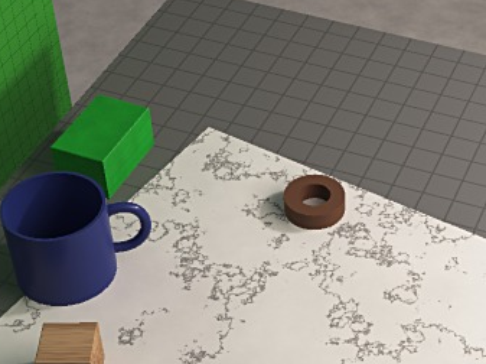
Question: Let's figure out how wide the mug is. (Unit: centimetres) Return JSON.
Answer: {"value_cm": 12}

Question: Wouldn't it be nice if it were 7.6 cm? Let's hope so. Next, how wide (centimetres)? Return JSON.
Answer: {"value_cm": 12}

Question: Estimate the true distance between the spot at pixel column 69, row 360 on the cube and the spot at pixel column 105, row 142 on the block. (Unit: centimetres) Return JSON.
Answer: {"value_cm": 27.7}

